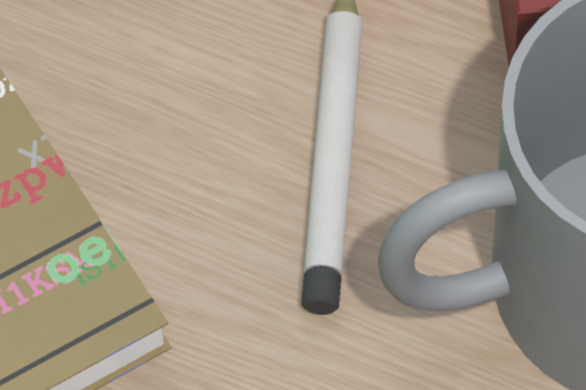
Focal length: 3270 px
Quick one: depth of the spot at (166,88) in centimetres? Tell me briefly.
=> 98 centimetres.
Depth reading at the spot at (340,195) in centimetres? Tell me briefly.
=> Maybe 95 centimetres.
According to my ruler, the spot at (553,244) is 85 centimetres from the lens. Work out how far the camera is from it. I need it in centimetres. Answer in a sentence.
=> It's 85 centimetres.
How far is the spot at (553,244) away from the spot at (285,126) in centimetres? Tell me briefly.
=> 13.2 centimetres
